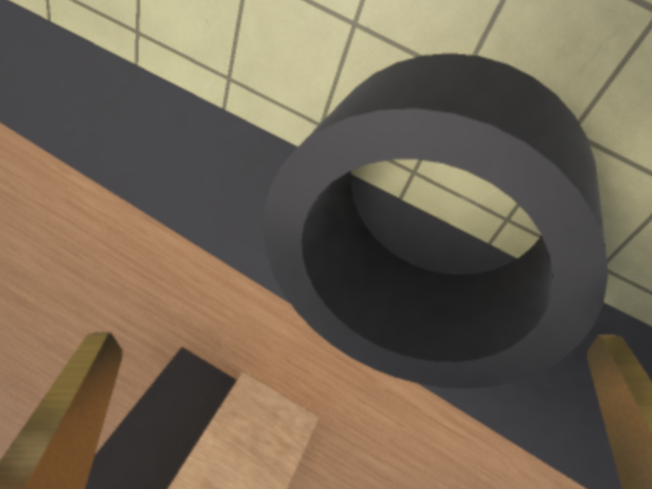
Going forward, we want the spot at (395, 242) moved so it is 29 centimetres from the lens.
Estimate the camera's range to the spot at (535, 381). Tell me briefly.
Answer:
Looks like 22 centimetres.
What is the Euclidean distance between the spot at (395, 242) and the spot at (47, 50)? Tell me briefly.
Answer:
The distance is about 17 centimetres.
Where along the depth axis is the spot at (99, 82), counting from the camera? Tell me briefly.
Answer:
Its depth is about 21 centimetres.
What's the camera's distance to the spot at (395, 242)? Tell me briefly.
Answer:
Approximately 20 centimetres.
